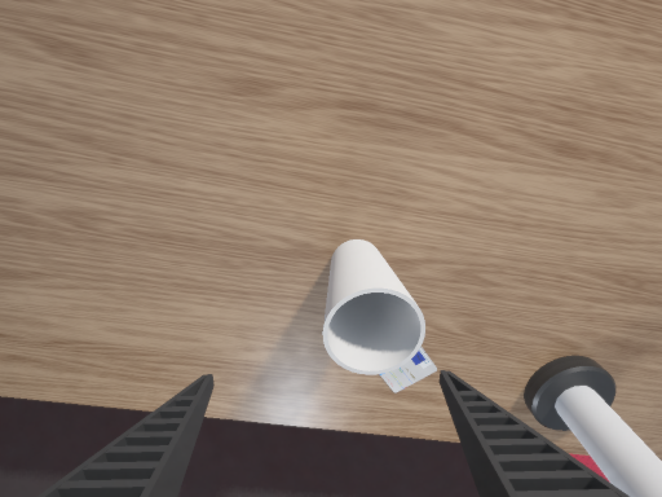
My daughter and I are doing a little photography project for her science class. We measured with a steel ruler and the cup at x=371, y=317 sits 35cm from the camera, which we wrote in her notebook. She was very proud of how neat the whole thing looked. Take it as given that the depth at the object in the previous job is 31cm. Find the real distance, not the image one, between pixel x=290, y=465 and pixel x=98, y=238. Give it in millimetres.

686

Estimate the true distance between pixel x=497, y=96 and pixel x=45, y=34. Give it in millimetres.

403

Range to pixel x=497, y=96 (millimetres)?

341

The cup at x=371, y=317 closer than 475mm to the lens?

Yes

